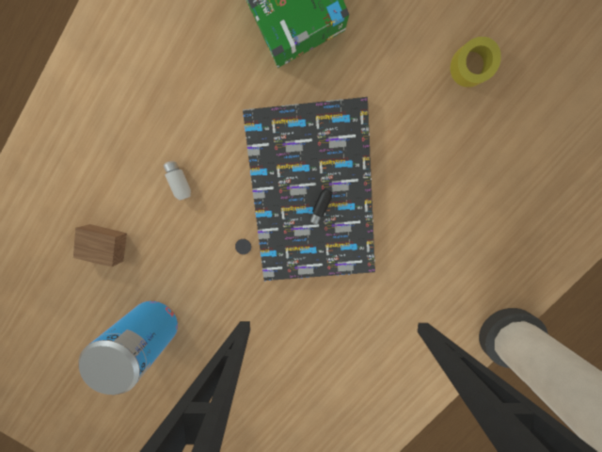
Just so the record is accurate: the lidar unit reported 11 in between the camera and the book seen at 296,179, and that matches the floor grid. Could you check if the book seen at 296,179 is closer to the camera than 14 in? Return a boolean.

true

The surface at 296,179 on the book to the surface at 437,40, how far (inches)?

7.2 in

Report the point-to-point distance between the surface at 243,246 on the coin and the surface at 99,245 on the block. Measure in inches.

5.8 in

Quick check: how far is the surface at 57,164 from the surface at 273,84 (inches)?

9.4 in

